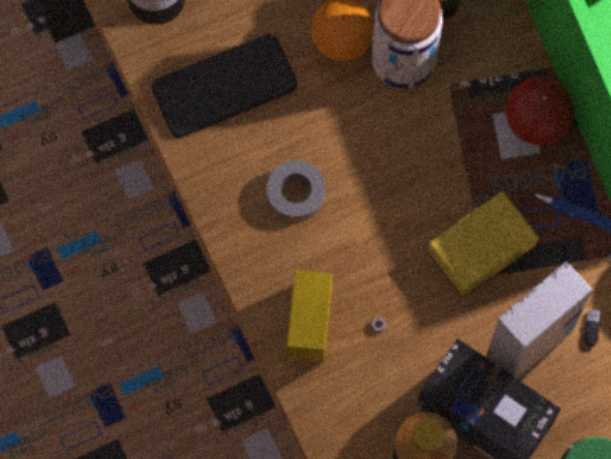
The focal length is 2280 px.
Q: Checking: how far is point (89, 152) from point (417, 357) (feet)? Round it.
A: That's roughly 3 feet.
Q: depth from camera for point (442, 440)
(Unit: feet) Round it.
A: That's 7 feet.
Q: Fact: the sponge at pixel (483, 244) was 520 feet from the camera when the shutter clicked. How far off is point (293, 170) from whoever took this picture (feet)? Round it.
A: The camera is 8 feet from point (293, 170).
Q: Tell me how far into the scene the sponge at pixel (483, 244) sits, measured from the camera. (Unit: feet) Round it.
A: About 8 feet, going by the photo. Is 520 feet a typo?
